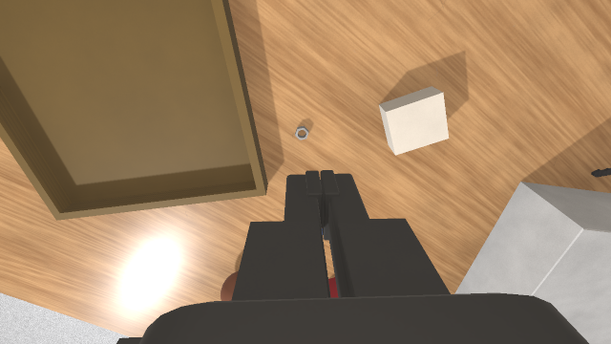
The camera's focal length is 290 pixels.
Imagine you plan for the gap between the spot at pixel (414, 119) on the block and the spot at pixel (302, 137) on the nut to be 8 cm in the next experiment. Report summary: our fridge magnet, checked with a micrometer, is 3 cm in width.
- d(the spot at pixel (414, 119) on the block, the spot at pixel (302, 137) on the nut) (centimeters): 9
